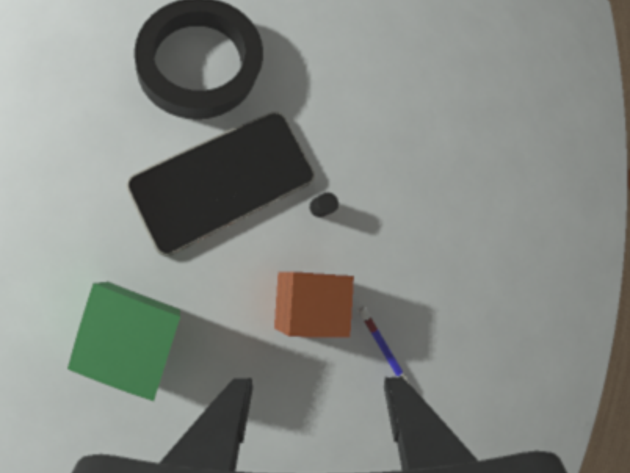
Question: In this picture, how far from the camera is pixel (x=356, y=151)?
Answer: 36.4 centimeters.

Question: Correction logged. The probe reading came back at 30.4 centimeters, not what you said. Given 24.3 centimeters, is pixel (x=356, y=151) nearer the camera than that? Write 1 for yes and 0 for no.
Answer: 0

